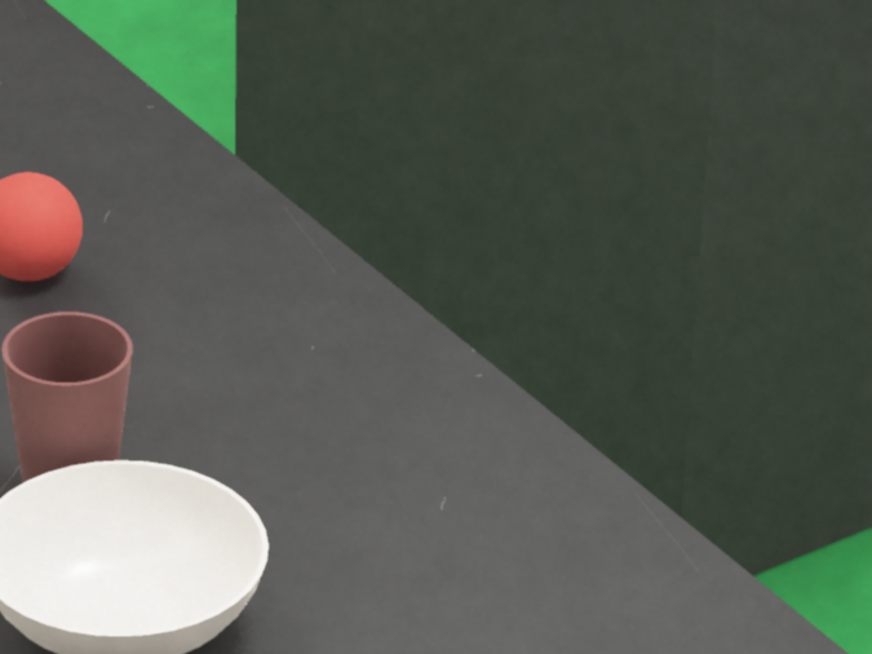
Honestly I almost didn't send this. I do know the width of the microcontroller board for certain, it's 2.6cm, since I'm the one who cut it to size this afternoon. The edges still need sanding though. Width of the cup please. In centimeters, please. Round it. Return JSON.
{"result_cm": 7}
